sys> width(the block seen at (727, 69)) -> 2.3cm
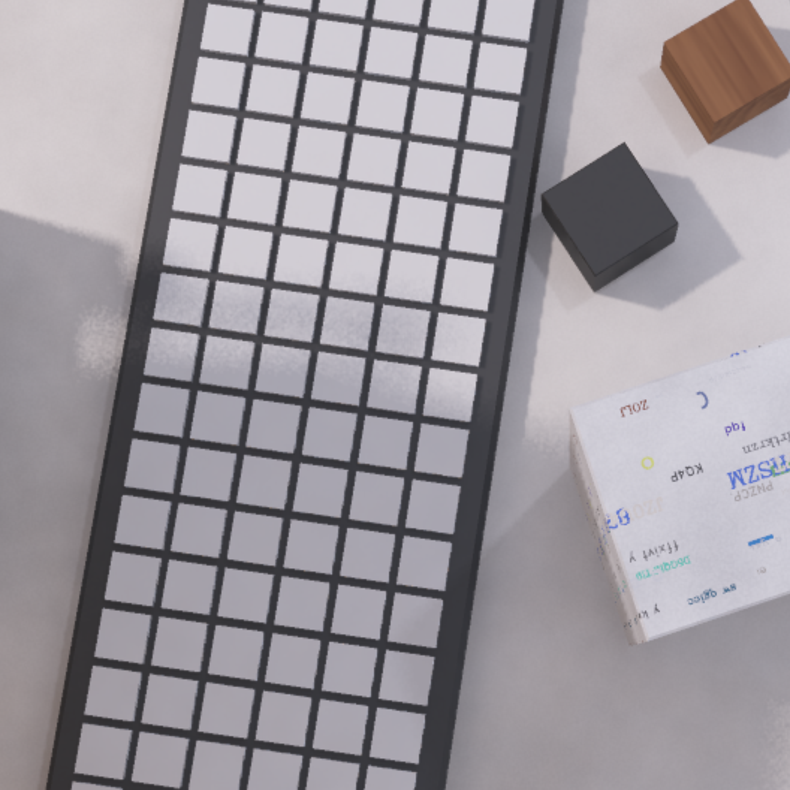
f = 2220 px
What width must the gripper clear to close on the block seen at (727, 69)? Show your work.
Actual size = 2.3 cm (given)
No estimate is needed, so the answer is 2.3 cm.
